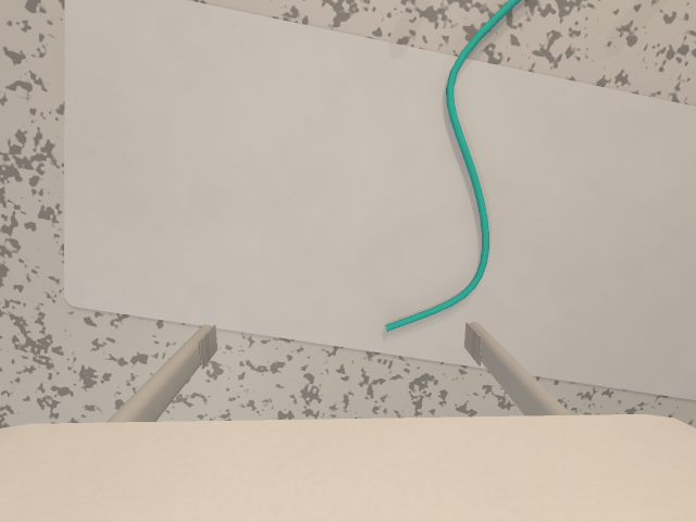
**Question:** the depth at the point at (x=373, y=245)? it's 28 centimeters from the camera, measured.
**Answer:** 28 centimeters

